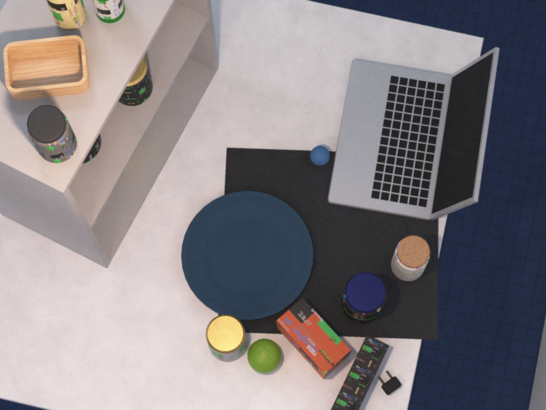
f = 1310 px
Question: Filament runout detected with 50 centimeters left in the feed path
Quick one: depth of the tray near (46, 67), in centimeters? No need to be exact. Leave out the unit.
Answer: 211

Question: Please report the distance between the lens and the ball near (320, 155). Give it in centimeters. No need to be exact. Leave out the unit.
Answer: 260

